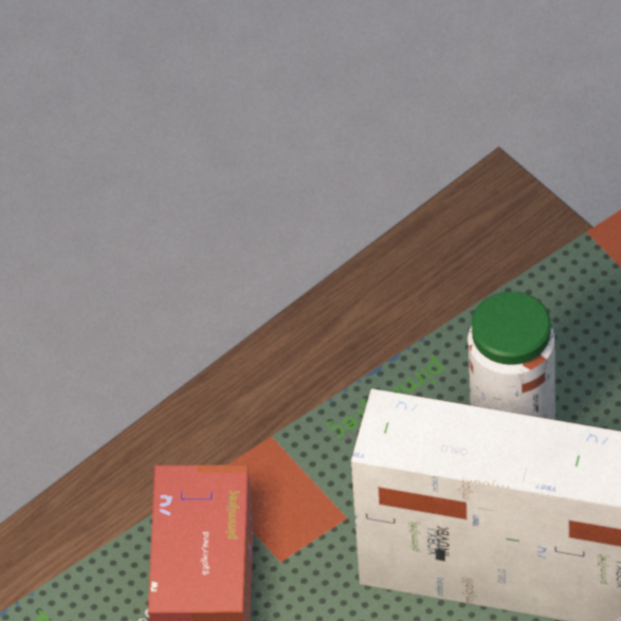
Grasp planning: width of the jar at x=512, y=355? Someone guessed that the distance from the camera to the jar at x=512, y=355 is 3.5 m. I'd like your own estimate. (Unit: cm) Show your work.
Distance ~ 392.0 cm
Edge pixels: (469, 355), (553, 355)
Size in the image = 553 - 469 = 84 px
Focal length ~ 5580 px
Physical size = distance * size in the image / focal length = 392.0 * 84 / 5580 = 5.9 cm
